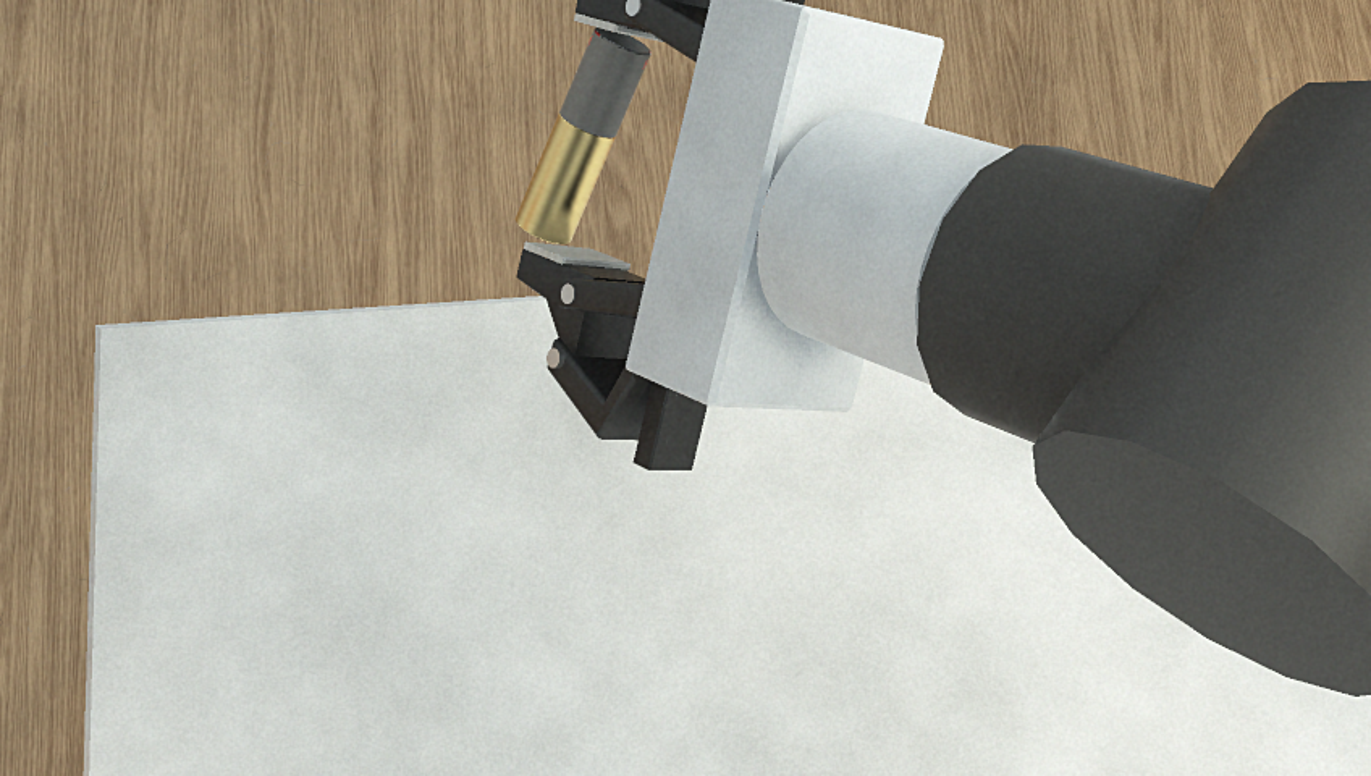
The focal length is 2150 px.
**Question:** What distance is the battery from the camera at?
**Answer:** approx. 0.495 metres

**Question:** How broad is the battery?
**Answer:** approx. 0.014 metres

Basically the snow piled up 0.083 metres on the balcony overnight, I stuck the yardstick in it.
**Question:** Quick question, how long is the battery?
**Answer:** approx. 0.052 metres

